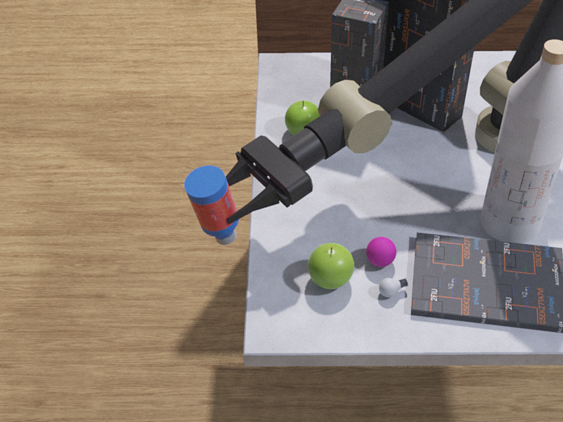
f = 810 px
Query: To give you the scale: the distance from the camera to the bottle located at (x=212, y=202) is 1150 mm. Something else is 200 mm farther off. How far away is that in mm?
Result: 1350 mm
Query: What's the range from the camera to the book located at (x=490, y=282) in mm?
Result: 1230 mm
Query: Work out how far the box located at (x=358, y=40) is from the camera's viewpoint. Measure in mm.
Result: 1383 mm
